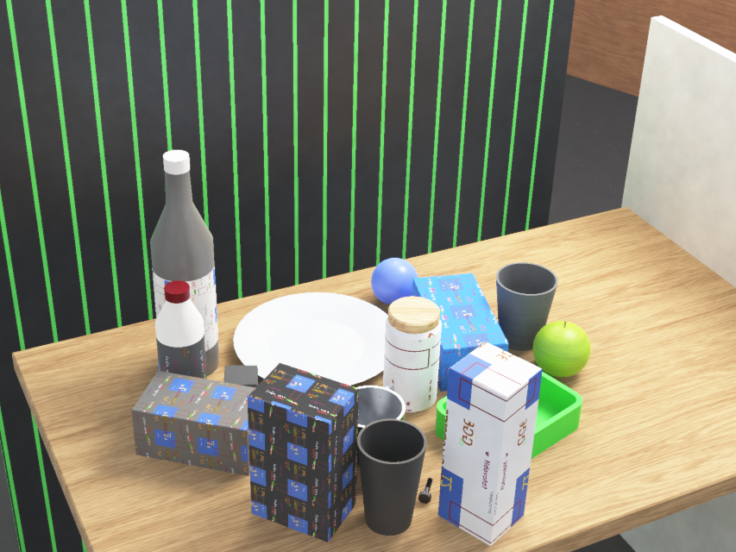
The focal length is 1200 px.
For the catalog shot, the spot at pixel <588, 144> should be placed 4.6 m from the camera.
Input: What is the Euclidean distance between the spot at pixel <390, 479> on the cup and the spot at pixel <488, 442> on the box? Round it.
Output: The direct distance between the spot at pixel <390, 479> on the cup and the spot at pixel <488, 442> on the box works out to 0.1 m.
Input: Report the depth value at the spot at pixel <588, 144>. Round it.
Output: Measured from the camera, the spot at pixel <588, 144> is 3.6 m away.
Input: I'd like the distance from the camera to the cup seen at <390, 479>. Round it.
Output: The camera sees the cup seen at <390, 479> at a depth of 1.3 m.
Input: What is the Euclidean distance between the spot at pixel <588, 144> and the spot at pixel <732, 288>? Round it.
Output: As the crow flies, the spot at pixel <588, 144> to the spot at pixel <732, 288> is 1.9 m.
